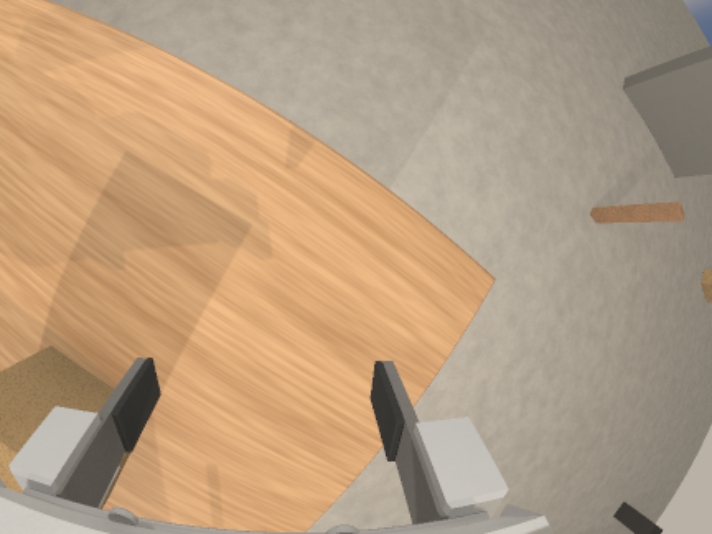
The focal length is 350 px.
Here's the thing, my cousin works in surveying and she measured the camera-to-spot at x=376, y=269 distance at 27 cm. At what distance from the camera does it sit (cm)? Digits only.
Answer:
27
